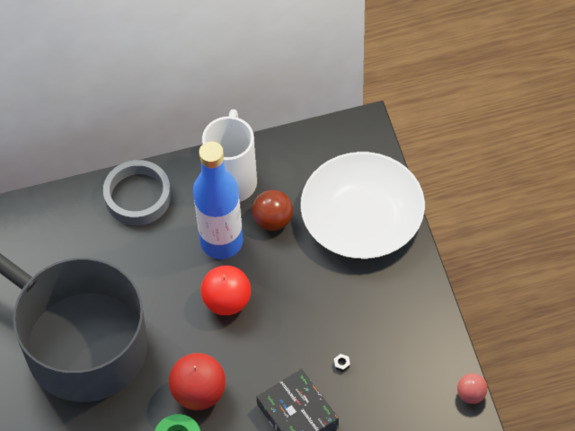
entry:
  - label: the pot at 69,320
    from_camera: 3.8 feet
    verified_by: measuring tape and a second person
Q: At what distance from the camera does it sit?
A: 3.8 feet.
